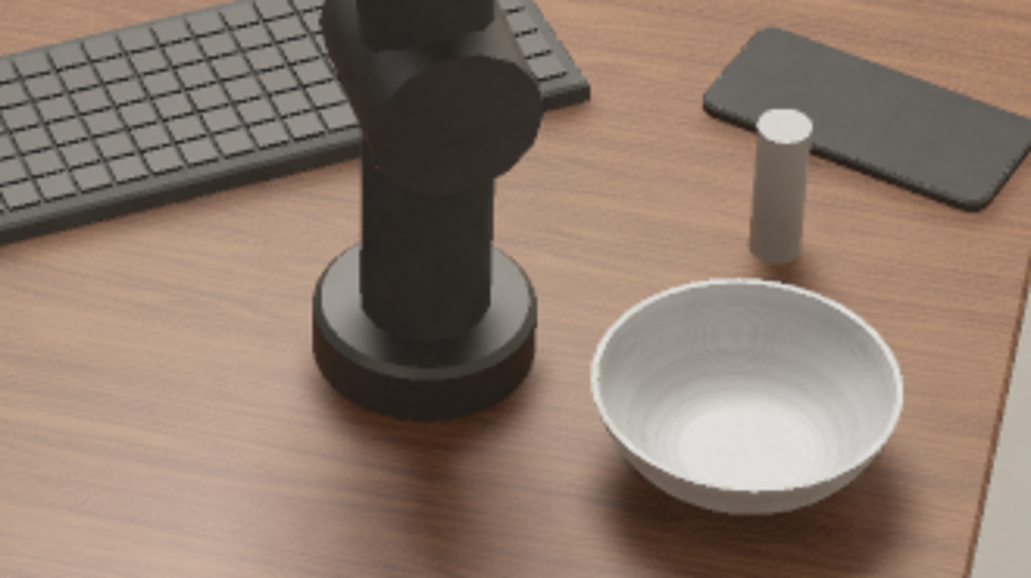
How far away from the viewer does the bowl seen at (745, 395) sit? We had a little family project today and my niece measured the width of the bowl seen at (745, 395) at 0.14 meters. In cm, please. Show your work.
Physical size = 14.0 cm (as stated)
Edges: (595, 396), (901, 396)
Apparent size = 901 − 595 = 306 px
Focal length ≈ 4950 px
Depth = focal length × physical size / apparent size = 4950 × 14.0 / 306 = 226.5 cm
